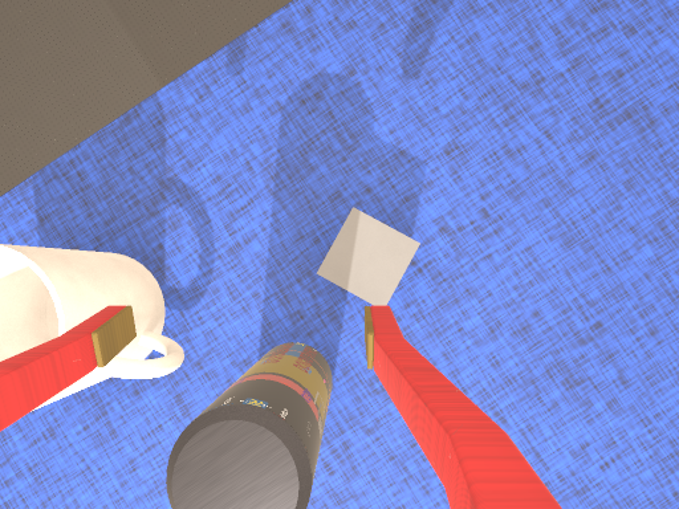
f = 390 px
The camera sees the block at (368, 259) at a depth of 227 millimeters.
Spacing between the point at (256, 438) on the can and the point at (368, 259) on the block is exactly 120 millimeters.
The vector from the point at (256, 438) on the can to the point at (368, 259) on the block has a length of 120 millimeters.
